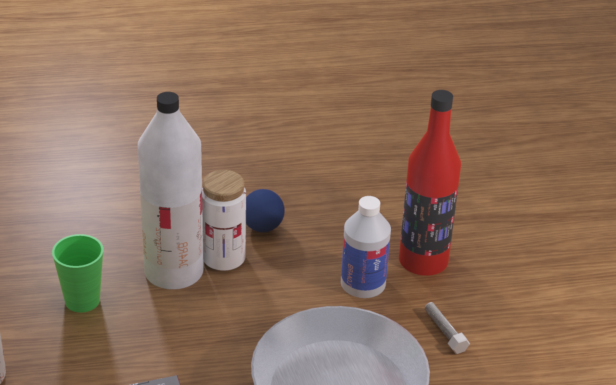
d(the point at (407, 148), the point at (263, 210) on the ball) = 0.34 m.
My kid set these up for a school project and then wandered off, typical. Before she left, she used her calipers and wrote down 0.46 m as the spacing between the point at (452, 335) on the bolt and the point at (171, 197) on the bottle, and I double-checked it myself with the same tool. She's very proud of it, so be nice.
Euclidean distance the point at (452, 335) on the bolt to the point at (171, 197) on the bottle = 0.46 m.
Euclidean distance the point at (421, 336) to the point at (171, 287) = 0.39 m.
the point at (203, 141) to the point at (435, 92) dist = 0.56 m.
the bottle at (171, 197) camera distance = 1.99 m.
